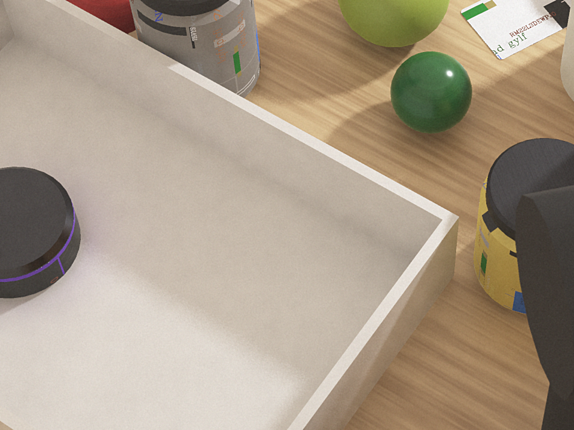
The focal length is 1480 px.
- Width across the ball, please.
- 5.5 cm
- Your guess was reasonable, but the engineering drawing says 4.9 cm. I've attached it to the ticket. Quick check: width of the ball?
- 4.9 cm
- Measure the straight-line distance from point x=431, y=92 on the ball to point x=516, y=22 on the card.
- 11.5 cm
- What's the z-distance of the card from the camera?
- 96.3 cm
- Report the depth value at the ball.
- 87.9 cm
